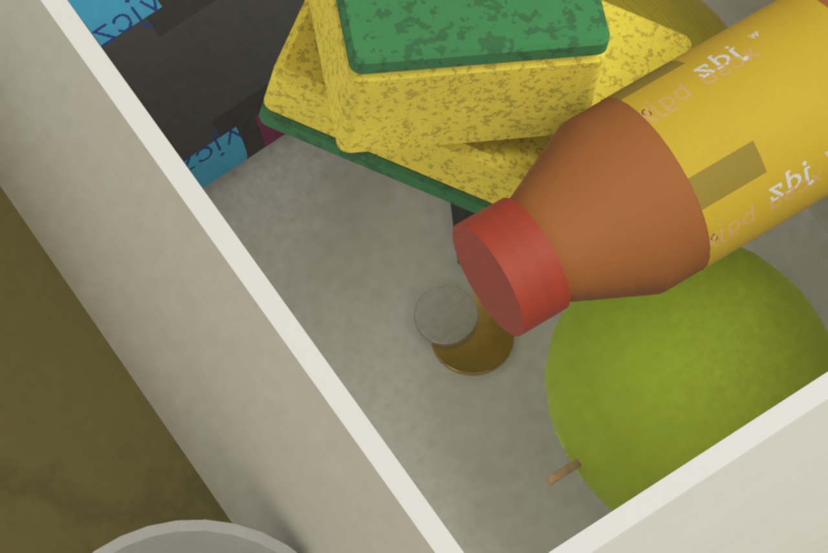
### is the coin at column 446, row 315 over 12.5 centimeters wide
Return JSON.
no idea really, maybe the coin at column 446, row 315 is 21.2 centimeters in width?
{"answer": false}

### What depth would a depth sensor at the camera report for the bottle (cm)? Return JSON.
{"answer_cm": 71.1}

